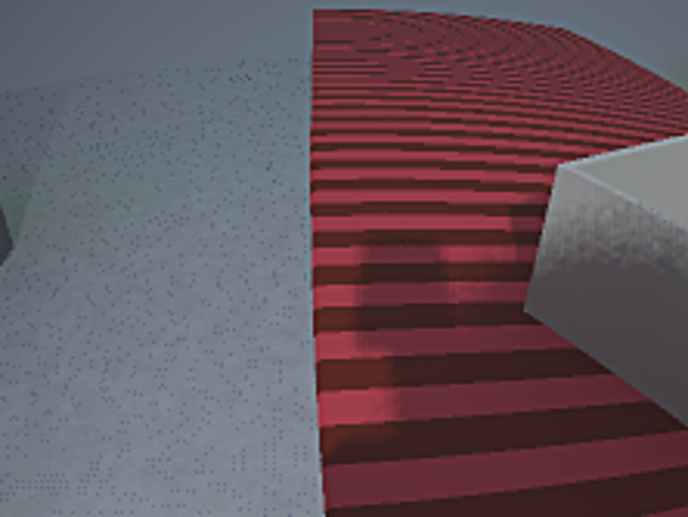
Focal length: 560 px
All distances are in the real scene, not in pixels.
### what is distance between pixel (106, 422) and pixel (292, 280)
66.1 cm.

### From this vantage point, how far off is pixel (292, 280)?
159.5 cm.

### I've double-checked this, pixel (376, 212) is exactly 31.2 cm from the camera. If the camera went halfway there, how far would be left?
15.6 cm.

